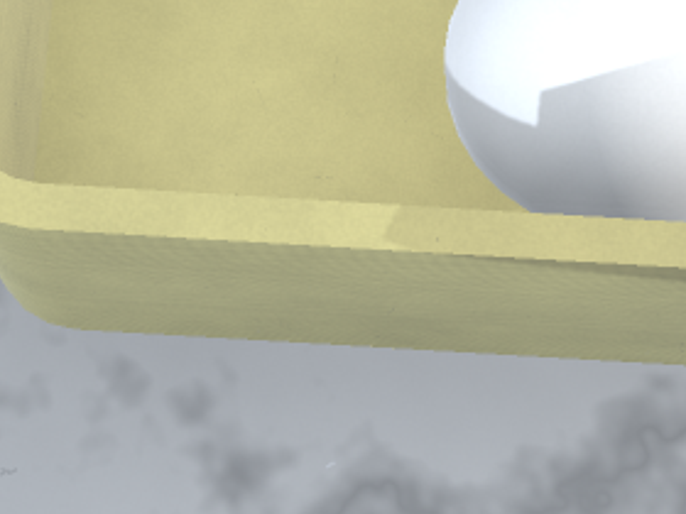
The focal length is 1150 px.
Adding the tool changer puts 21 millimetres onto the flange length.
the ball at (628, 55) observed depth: 196 millimetres
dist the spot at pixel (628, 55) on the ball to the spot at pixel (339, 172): 74 millimetres
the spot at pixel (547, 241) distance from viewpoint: 178 millimetres
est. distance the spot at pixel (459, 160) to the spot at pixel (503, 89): 48 millimetres
